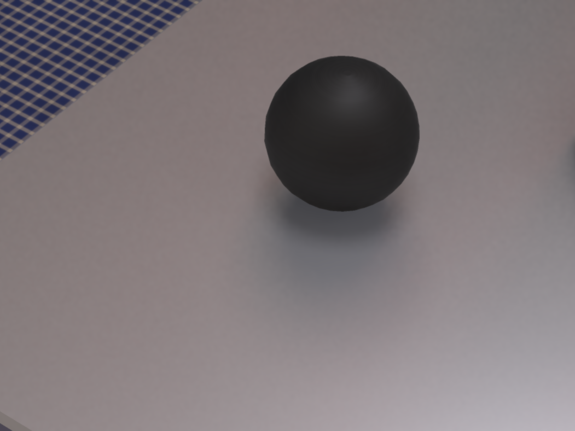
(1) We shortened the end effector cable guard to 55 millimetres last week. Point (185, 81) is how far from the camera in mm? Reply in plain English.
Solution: The camera is 522 millimetres from point (185, 81).
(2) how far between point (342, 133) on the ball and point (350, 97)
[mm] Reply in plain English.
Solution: Looks like 11 millimetres.
